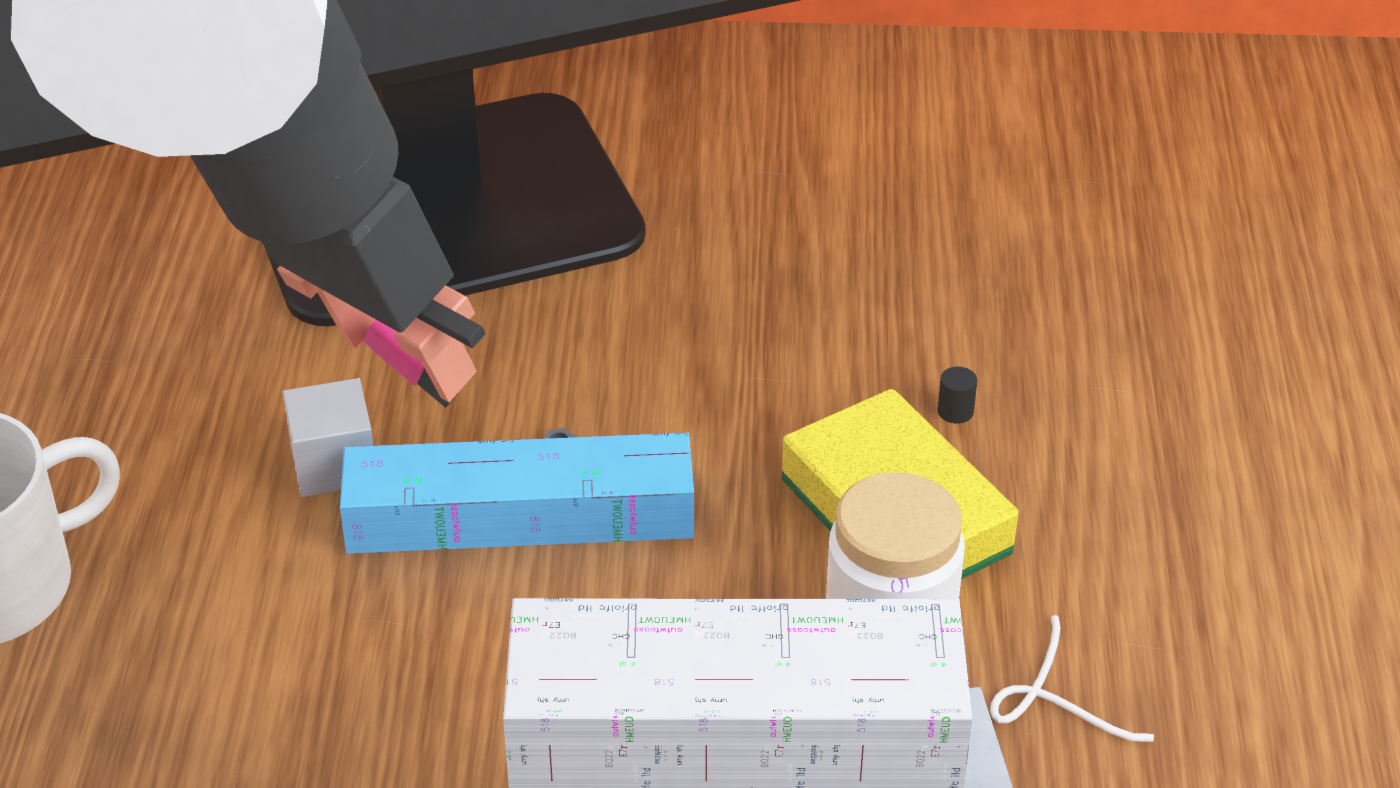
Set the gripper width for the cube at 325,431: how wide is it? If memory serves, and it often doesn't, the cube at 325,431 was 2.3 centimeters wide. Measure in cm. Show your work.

Depth: about 125.9 cm
Endpoints: (291, 443), (371, 430)
Apparent size = sqrt((371 - 291)^2 + (443 - 430)^2) = 81 px
Focal length: about 2390 px
Actual size = depth * apparent size / focal length = 125.9 * 81 / 2390 = 4.3 cm
